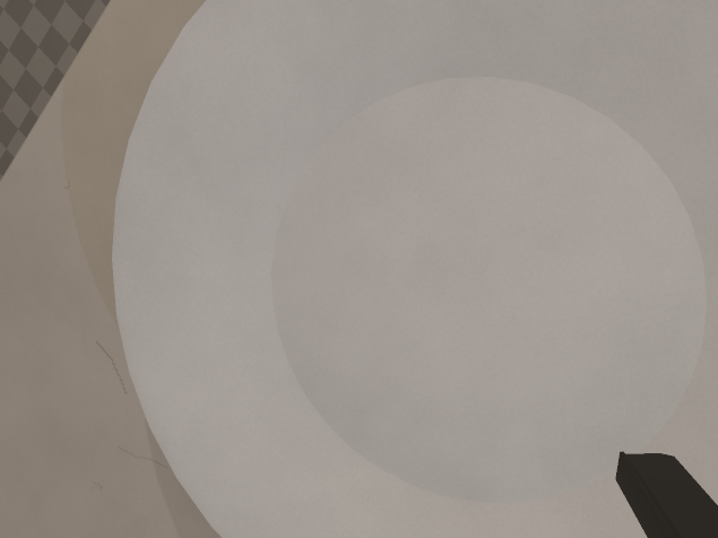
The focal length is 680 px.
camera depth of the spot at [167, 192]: 7.7 in
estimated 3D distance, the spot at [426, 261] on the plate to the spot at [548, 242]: 1.3 in
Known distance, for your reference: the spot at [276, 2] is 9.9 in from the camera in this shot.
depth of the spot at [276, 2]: 9.9 in
